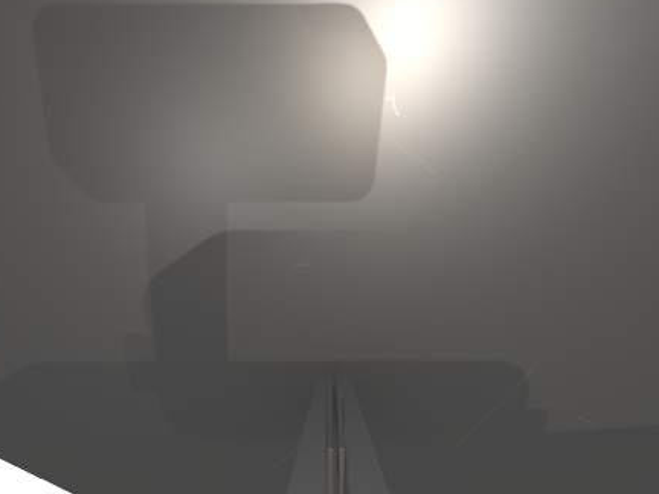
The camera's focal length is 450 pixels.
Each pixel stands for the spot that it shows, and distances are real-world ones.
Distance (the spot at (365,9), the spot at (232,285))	5 centimetres
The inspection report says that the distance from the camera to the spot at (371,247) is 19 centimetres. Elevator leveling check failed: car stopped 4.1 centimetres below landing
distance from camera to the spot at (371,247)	19 centimetres
